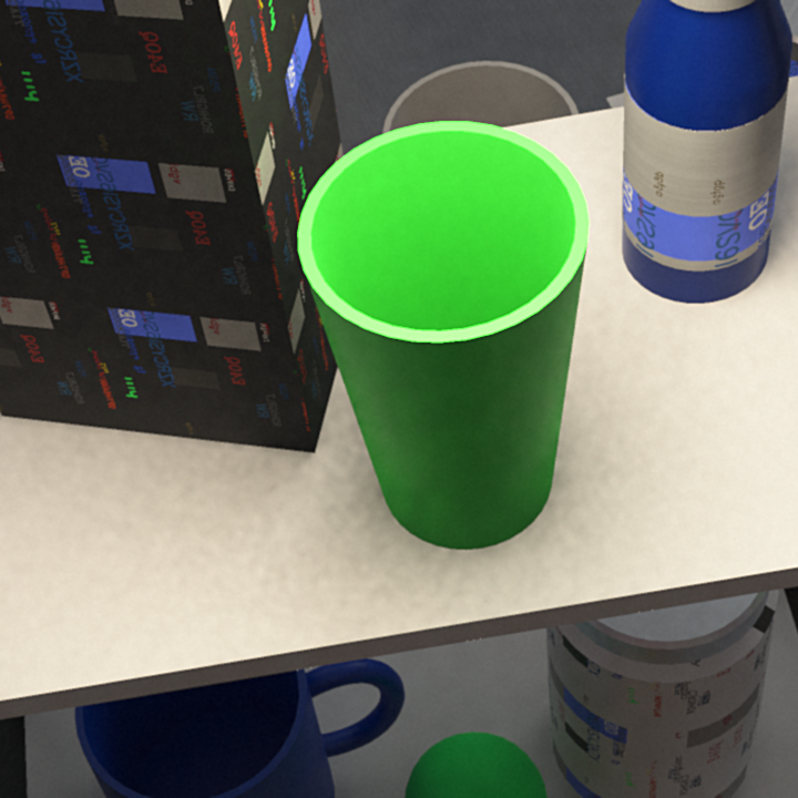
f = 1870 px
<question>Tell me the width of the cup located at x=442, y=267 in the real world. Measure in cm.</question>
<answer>6.2 centimetres</answer>
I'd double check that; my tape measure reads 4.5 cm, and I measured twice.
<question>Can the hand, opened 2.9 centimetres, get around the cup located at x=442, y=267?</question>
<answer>No</answer>
